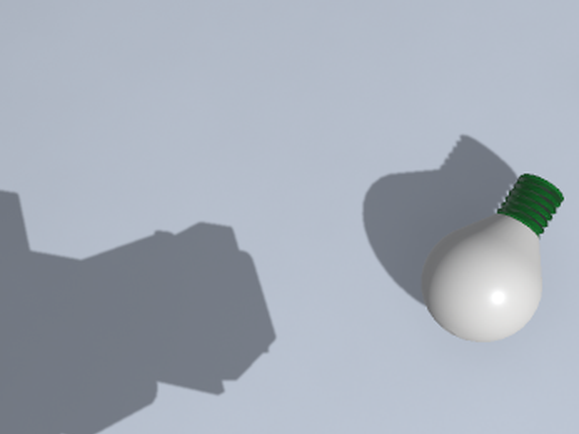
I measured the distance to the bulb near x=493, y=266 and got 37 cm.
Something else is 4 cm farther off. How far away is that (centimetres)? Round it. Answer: 41
